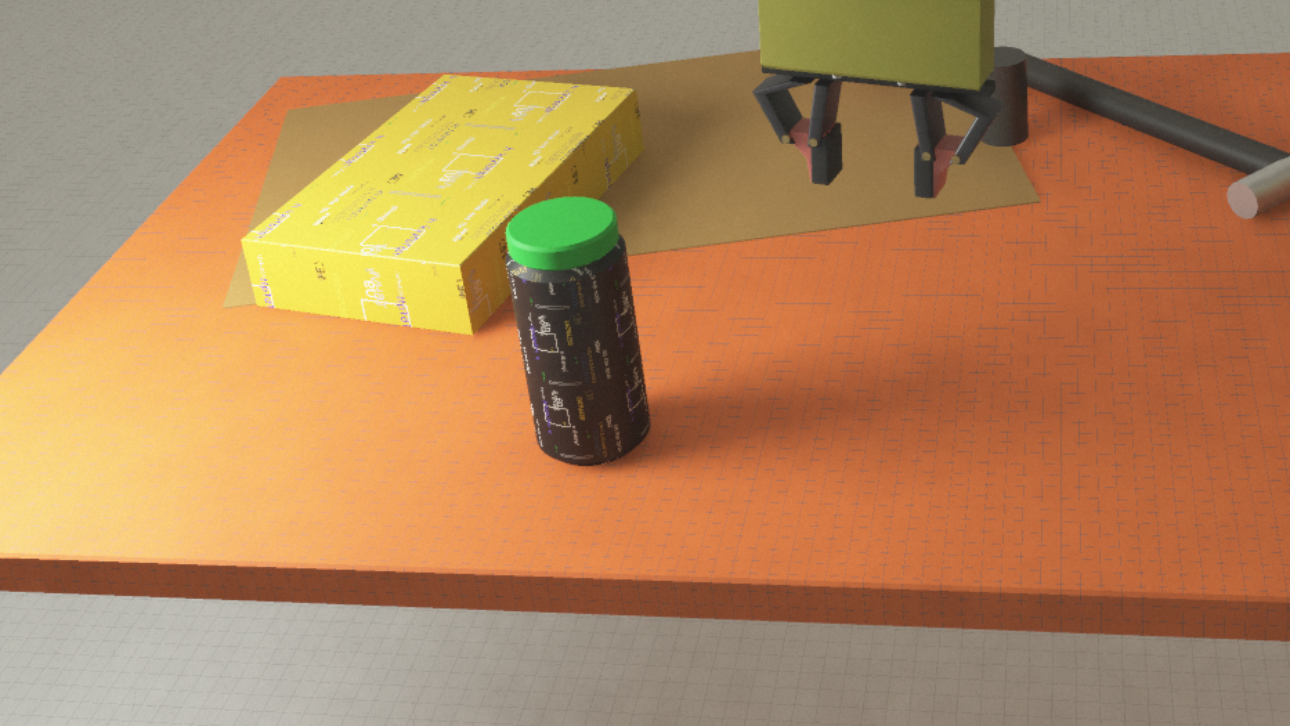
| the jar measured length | 16 centimeters. |
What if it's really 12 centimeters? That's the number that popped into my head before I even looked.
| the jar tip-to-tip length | 16 centimeters. |
